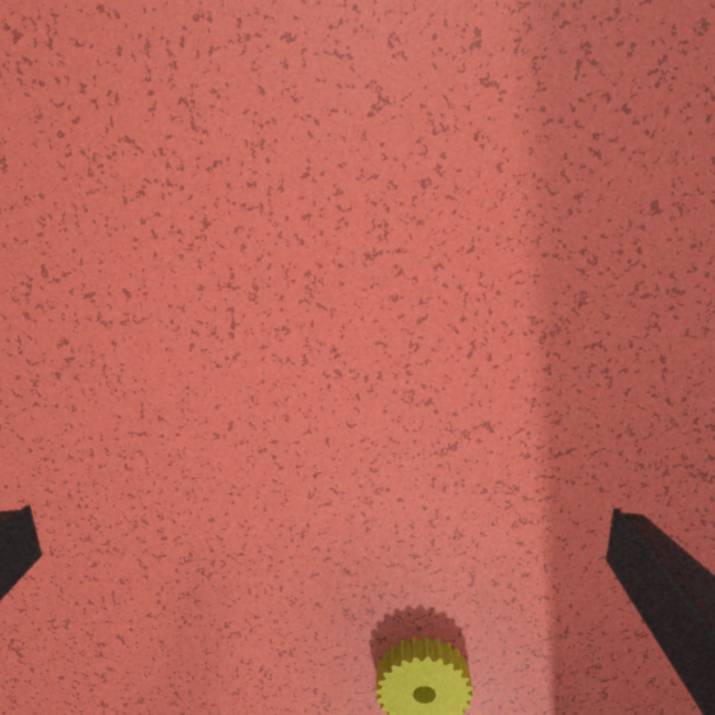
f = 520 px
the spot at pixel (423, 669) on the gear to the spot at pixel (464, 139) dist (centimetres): 20.8
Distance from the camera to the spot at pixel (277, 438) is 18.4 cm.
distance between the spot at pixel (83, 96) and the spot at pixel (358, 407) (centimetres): 12.7
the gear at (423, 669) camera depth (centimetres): 20
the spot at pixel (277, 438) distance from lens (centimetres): 18.4
